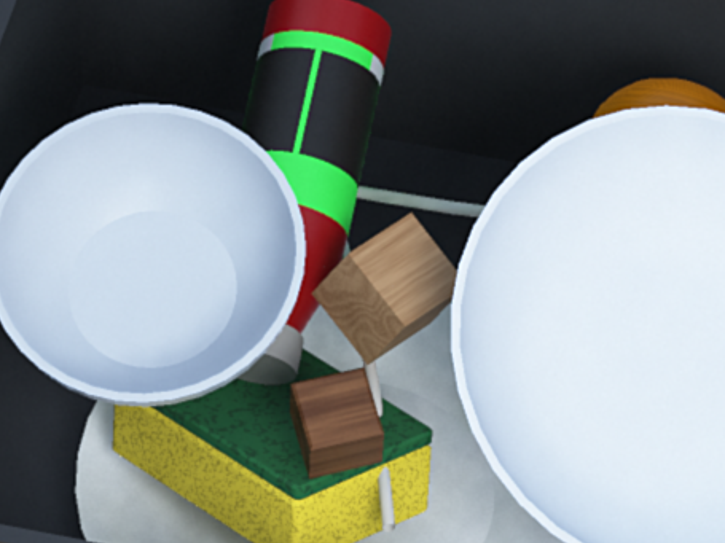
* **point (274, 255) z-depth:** 2.22 m.
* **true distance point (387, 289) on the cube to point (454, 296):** 0.04 m.
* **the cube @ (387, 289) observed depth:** 2.21 m.
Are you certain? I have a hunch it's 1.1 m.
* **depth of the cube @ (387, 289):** 2.21 m.
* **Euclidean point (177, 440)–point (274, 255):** 0.07 m.
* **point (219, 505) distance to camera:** 2.23 m.
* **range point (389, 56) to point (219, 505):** 0.21 m.
